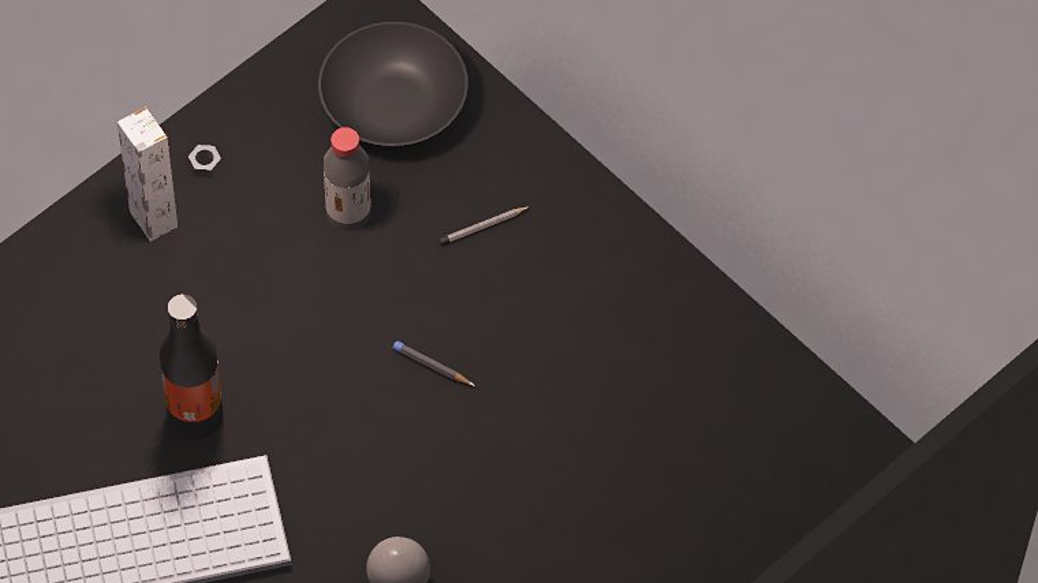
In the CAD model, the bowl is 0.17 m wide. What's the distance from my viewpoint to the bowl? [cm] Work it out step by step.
Physical span = 17.0 cm (given)
Edges: (318, 84), (467, 84)
Apparent span = 467 − 318 = 149 px
Focal length ≈ 3840 px
Depth = focal length × physical span / apparent span = 3840 × 17.0 / 149 = 438.1 cm
